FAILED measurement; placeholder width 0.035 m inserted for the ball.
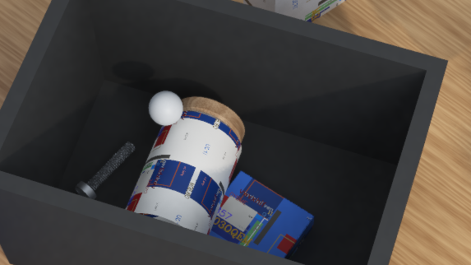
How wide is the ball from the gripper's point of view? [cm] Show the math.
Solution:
Depth ≈ 99.0 cm
Endpoints: (149, 108), (182, 108)
Span in the image = 182 - 149 = 33 px
Focal length ≈ 1240 px
Physical span = depth * span in the image / focal length = 99.0 * 33 / 1240 = 2.6 cm
